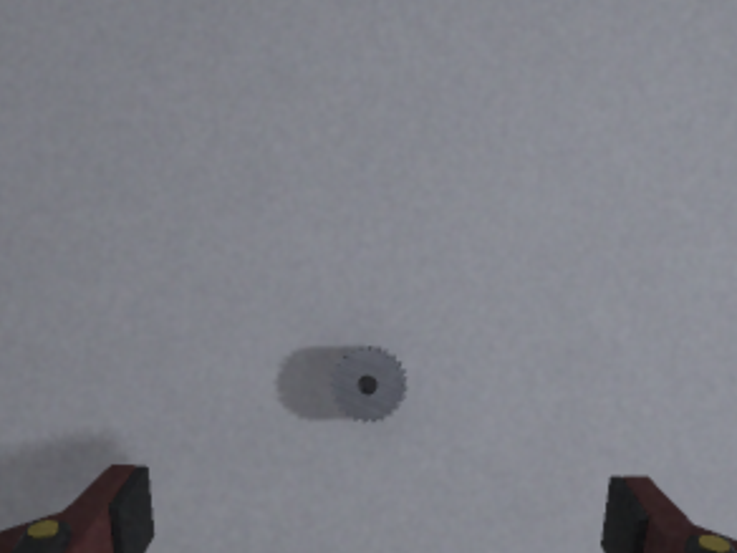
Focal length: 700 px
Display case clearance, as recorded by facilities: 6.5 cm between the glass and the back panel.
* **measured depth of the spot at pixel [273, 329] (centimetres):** 23.1
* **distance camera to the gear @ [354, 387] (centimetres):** 21.4
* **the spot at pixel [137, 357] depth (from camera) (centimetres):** 23.6
